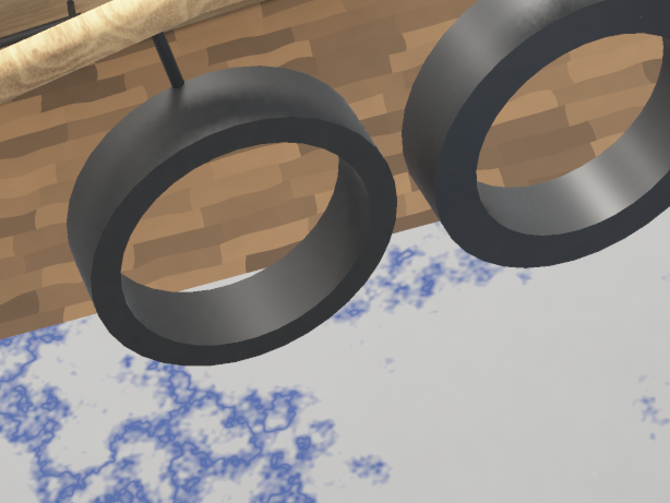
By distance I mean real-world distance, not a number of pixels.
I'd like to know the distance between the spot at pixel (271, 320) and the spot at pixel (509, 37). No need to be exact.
around 11 cm
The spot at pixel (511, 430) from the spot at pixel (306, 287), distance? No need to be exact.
around 25 cm
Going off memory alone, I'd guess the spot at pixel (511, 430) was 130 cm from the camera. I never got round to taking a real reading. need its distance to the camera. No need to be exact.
around 75 cm
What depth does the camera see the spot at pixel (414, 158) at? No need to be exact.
around 51 cm
